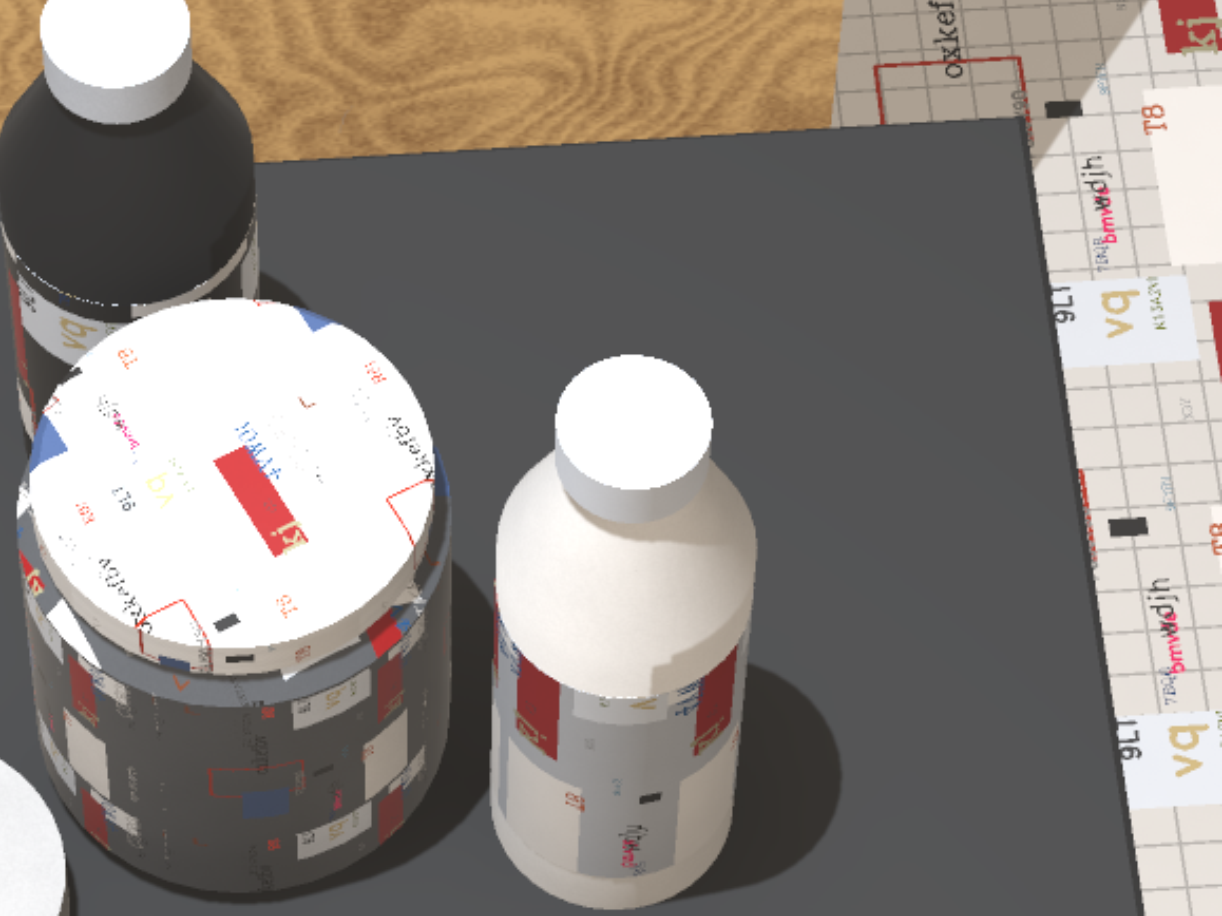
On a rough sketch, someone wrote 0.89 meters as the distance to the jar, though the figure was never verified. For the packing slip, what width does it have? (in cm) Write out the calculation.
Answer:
Depth ~ 125.5 cm
Edges: (24, 595), (450, 595)
Apparent size = 450 - 24 = 426 px
Focal length ~ 6200 px
Actual size = depth * apparent size / focal length = 125.5 * 426 / 6200 = 8.6 cm
